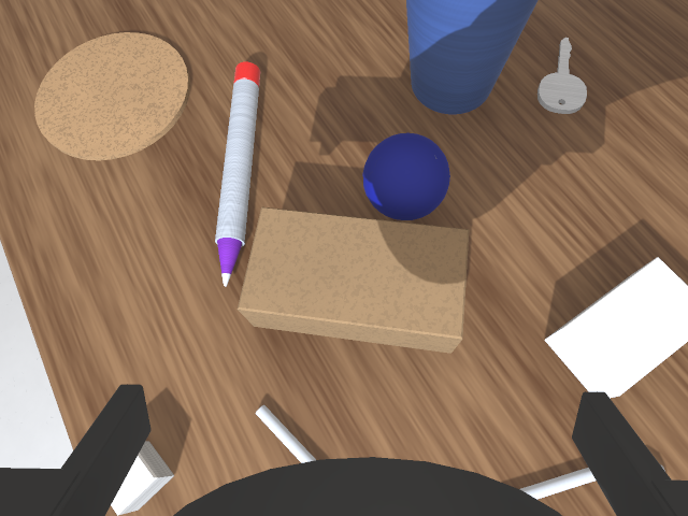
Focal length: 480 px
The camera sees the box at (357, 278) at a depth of 20.7 centimetres.
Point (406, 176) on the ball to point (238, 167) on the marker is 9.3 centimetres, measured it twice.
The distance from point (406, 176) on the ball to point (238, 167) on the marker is 9.3 centimetres.
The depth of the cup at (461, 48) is 22.3 centimetres.
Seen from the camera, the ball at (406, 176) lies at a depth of 21.6 centimetres.
